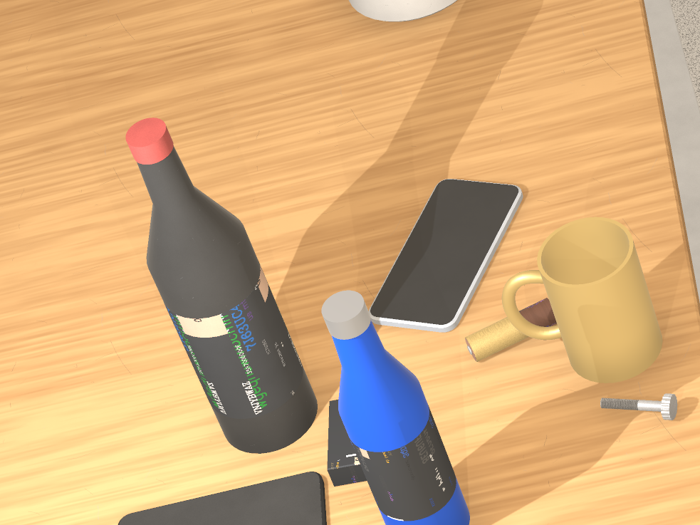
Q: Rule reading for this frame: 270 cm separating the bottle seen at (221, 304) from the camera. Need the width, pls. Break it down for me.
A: Distance = 270.0 cm (your figure)
Edge pixels: (164, 304), (259, 264)
Size in pixels = √((259 - 164)² + (304 - 264)²) = 103 px
Focal length ≈ 3070 px
True size = distance · size in pixels / focal length = 270.0 · 103 / 3070 = 9.1 cm
